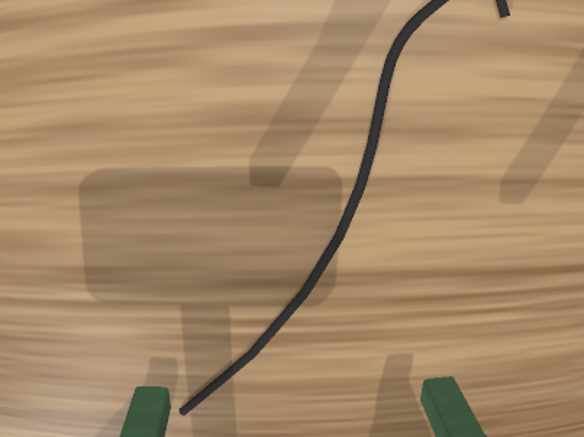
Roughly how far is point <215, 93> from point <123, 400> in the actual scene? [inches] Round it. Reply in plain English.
Straight-line distance, point <215, 93> to point <123, 400>: 5 inches.
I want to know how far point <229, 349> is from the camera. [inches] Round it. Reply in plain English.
The depth of point <229, 349> is 7 inches.
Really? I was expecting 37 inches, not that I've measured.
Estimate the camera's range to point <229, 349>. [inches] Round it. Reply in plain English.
Point <229, 349> sits 7 inches from the camera.
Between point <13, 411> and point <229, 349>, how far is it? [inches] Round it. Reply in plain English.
The direct distance between point <229, 349> and point <13, 411> works out to 4 inches.
